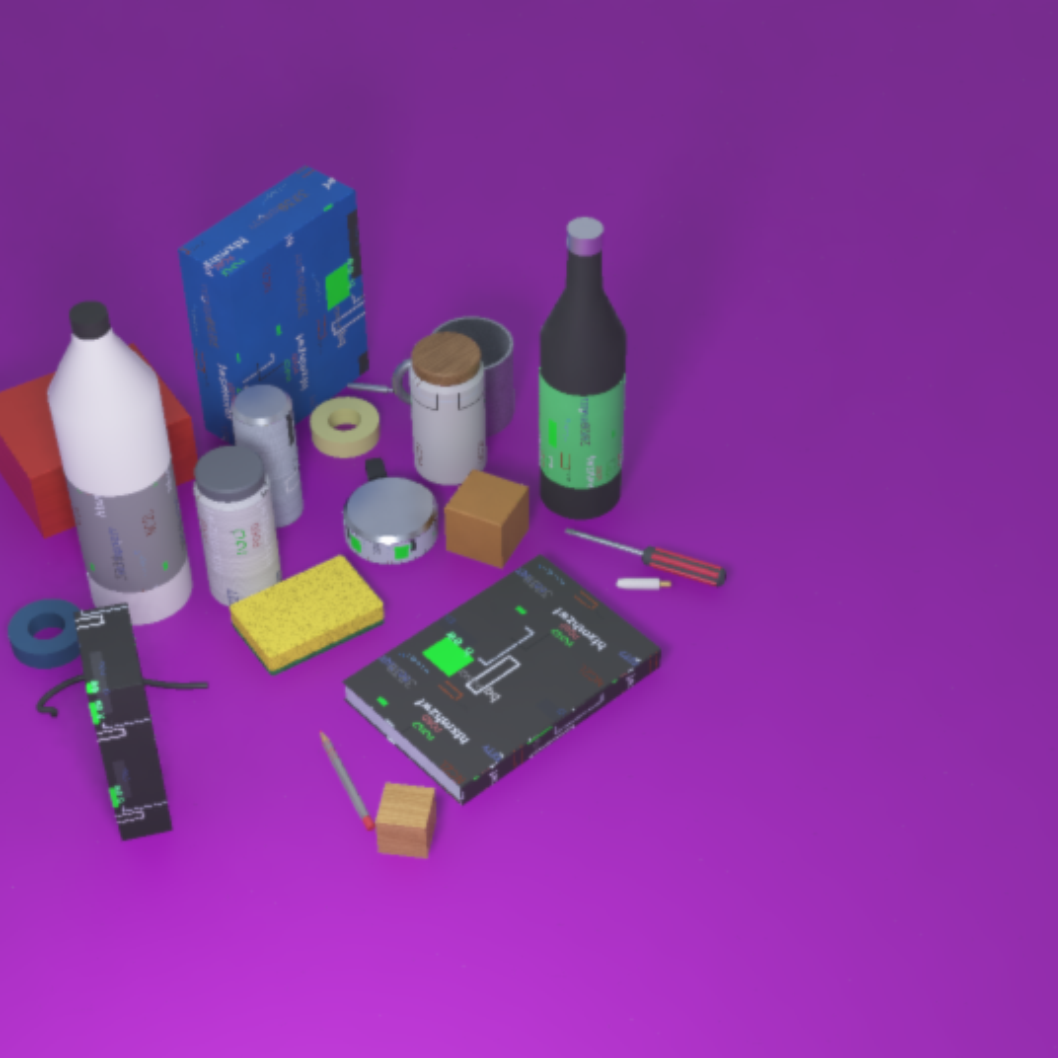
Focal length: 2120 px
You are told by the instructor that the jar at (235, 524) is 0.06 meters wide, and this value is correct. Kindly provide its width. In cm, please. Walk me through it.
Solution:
Physical size = 6.0 cm (as stated)
Answer: 6.0 cm
